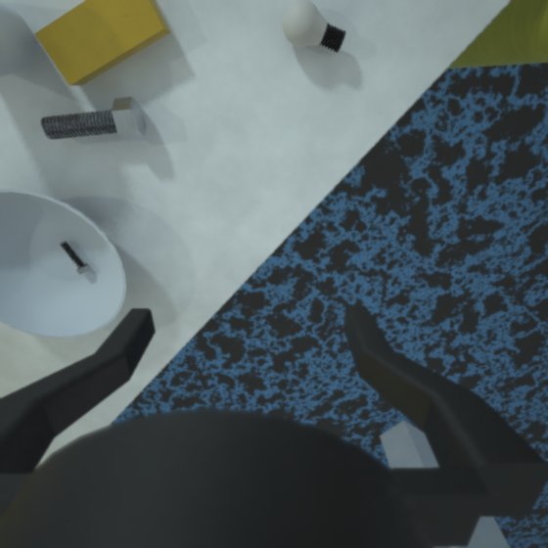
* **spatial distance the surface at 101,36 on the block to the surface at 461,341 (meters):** 1.56
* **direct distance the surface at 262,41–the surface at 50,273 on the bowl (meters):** 0.337
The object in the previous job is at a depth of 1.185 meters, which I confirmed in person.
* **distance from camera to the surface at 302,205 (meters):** 0.369
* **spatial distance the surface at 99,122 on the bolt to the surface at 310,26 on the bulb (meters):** 0.196
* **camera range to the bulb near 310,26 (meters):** 0.267
